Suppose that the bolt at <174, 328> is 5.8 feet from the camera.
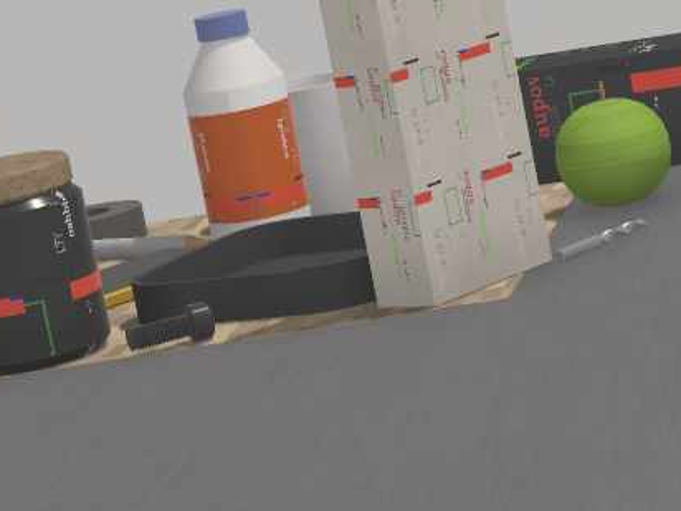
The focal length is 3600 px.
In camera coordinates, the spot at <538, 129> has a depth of 6.7 feet.
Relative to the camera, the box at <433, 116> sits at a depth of 5.7 feet.
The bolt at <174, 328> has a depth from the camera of 5.8 feet.
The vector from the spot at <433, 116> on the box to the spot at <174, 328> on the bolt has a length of 0.5 feet.
